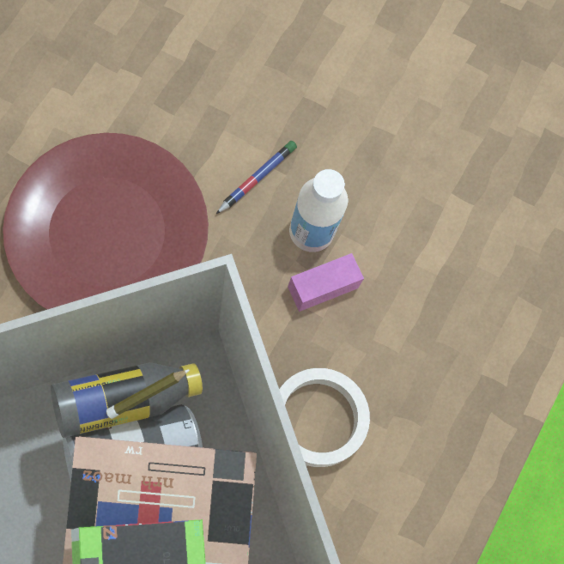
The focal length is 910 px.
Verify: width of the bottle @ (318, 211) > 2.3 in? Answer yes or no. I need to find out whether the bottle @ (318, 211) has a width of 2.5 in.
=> No
